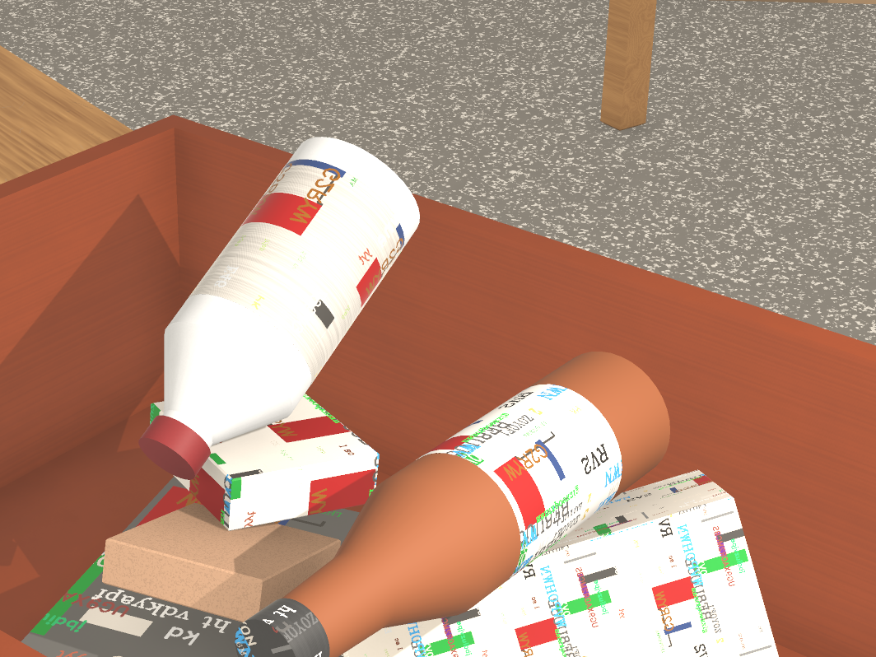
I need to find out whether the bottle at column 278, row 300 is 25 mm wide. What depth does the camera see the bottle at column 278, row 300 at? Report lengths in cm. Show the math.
True size ≈ 6.8 cm
Opposite edges: (208, 271), (330, 355)
Size in pixels = √((330 − 208)² + (355 − 271)²) = 148 px
Focal length ≈ 1870 px
Distance = focal length × true size / size in pixels = 1870 × 6.8 / 148 = 85.9 cm
